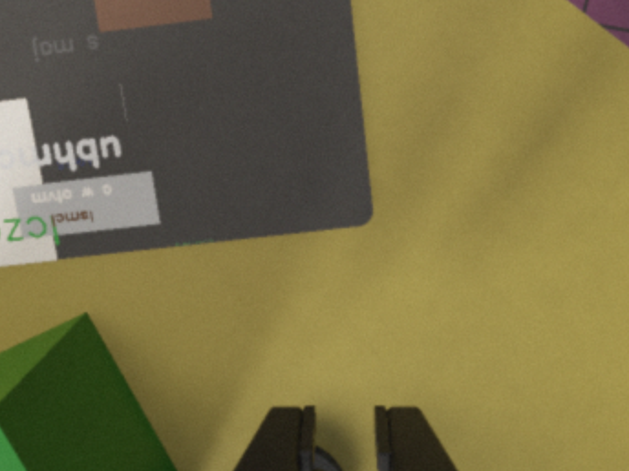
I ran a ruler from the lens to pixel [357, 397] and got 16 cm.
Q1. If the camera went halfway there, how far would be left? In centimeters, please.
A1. 8 cm

